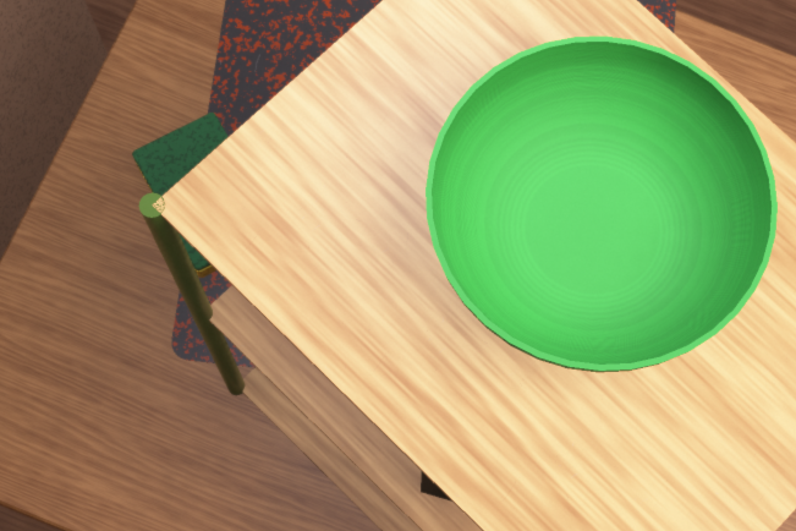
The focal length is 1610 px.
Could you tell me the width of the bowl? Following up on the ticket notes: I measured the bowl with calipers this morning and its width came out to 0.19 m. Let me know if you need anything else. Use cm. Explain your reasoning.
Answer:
Actual size = 19.0 cm (from the question)
No estimate is needed, so the answer is 19.0 cm.
